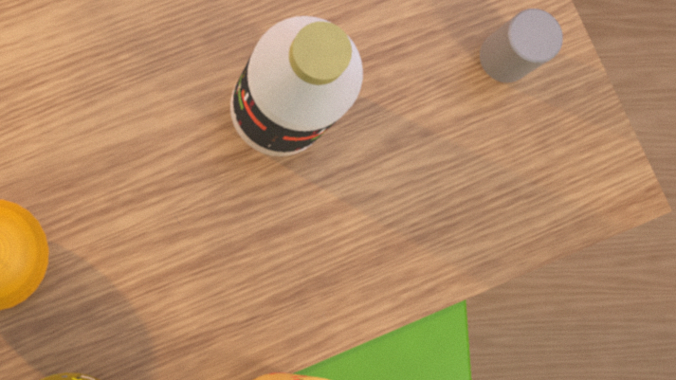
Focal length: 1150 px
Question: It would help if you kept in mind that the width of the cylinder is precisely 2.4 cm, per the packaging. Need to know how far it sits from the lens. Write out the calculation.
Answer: Actual size ≈ 2.4 cm (given)
Edges: (504, 24), (537, 67)
Apparent size = sqrt((537 - 504)^2 + (67 - 24)^2) = 54 px
Depth = focal length * actual size / apparent size = 1150 * 2.4 / 54 = 51.1 cm
